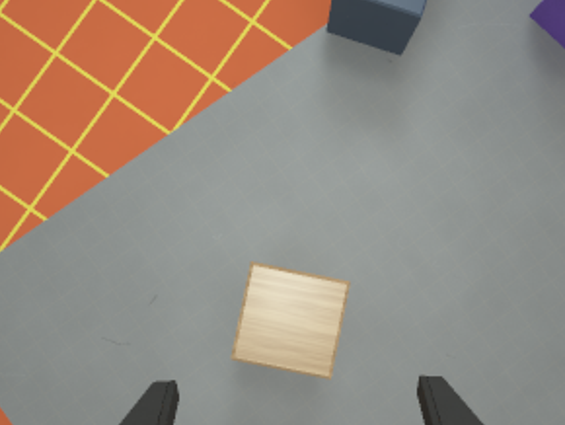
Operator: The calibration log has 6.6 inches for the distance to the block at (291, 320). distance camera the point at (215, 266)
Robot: Depth: 8.1 inches.
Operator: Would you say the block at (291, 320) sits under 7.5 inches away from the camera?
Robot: Yes
